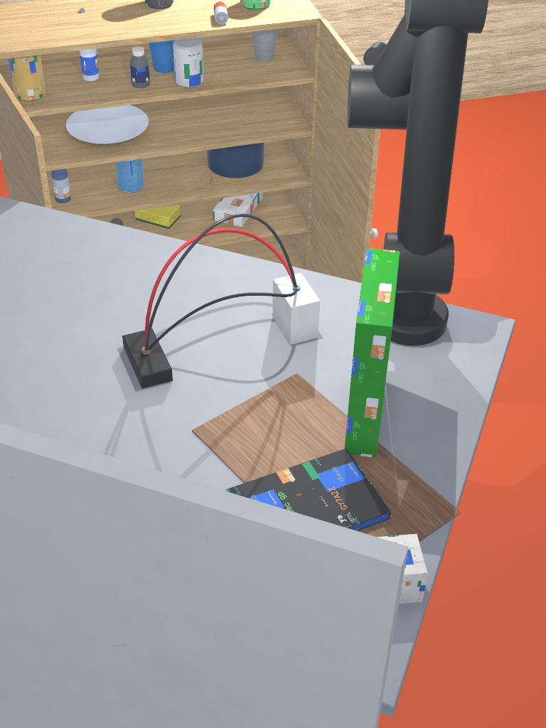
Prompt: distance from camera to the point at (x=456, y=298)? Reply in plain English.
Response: Close to 307 cm.

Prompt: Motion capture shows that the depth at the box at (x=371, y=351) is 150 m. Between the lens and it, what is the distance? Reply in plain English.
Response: Roughly 150 cm. The 150 m figure must have the wrong number or unit.

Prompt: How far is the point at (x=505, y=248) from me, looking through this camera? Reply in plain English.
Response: Looks like 326 cm.

